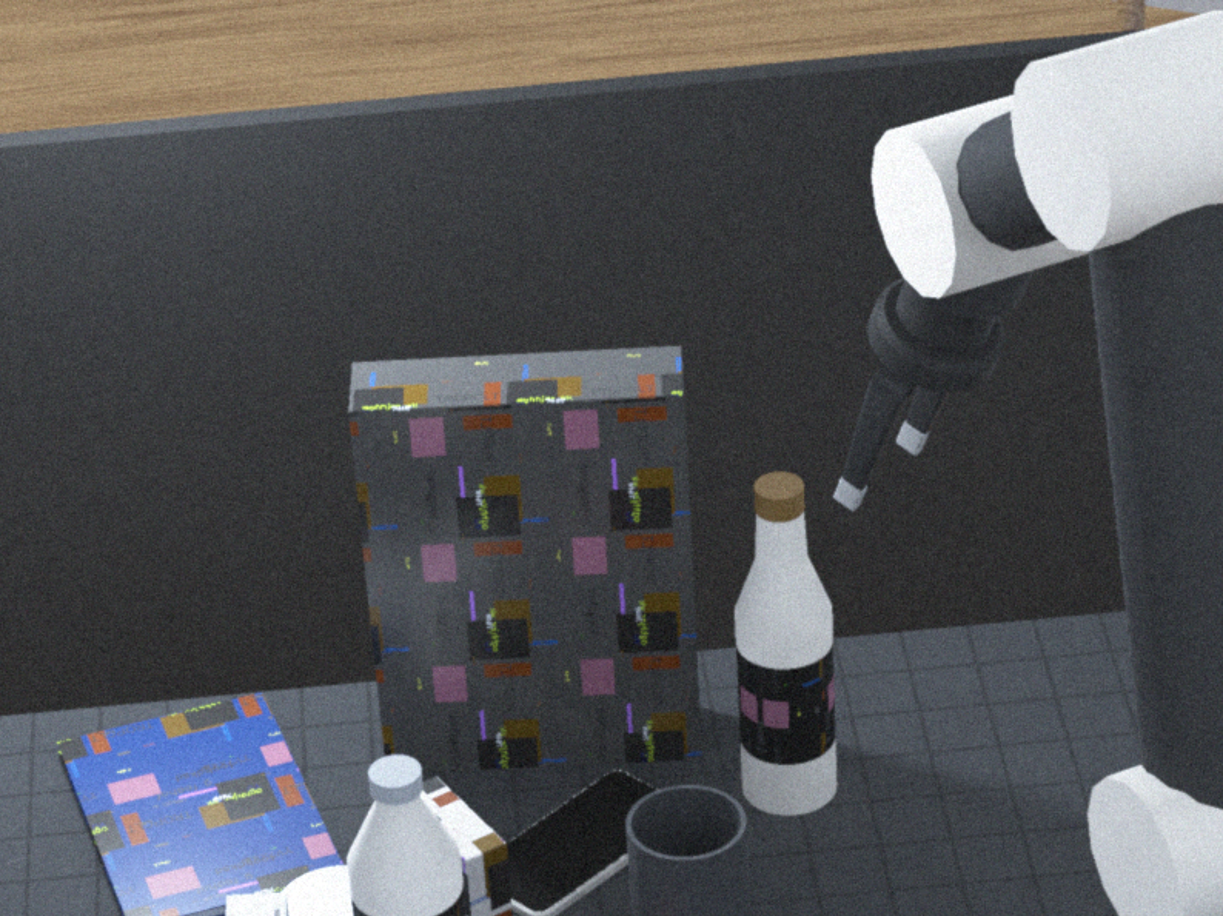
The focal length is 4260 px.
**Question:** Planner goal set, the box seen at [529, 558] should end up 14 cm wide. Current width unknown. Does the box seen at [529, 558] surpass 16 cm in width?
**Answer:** Yes

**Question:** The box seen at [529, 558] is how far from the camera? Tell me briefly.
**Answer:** Roughly 265 cm.

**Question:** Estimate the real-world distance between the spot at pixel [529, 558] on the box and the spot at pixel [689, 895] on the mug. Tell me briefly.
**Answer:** approx 27 cm

